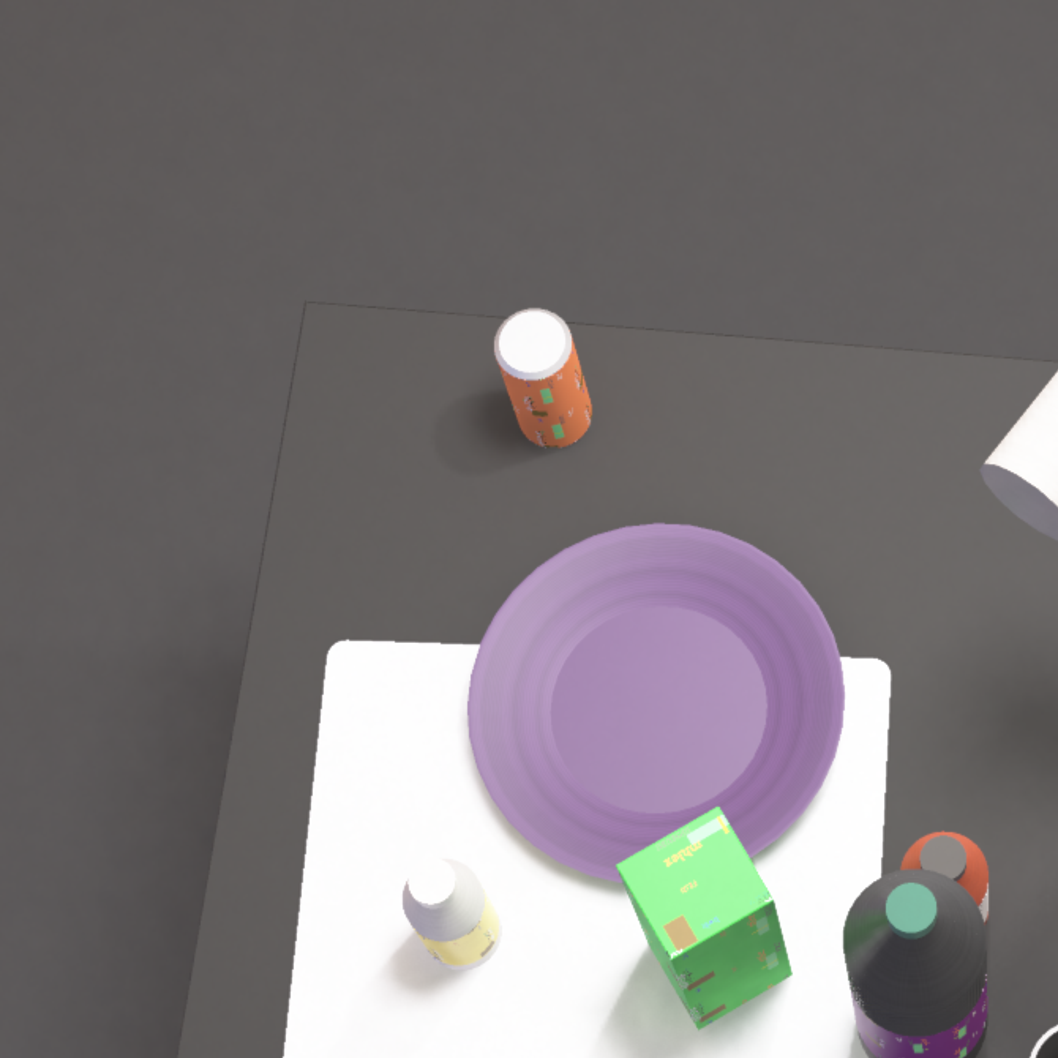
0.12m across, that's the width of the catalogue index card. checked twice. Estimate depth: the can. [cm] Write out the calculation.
Physical size ~ 5.2 cm
Opposite edges: (507, 390), (579, 366)
Size in the image = sqrt((579 - 507)**2 + (390 - 366)**2) = 76 px
Focal length ~ 3440 px
Distance = focal length * physical size / size in the image = 3440 * 5.2 / 76 = 235.4 cm
